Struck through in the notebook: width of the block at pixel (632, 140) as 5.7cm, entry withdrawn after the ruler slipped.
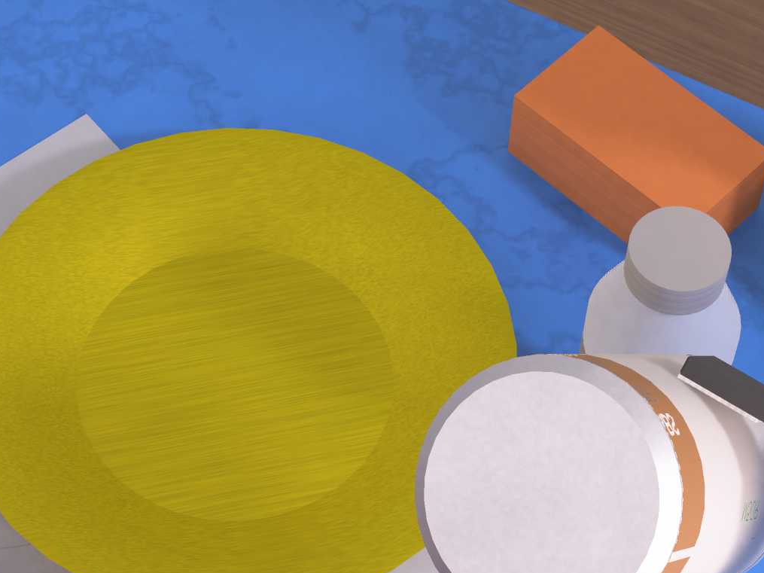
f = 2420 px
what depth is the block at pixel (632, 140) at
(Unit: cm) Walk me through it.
Physical span: about 5.5 cm
Endpoints: (590, 214), (683, 87)
Span in the image = sqrt((683 - 590)^2 + (214 - 87)^2) = 157 px
Depth = focal length * physical span / span in the image = 2420 * 5.5 / 157 = 84.8 cm
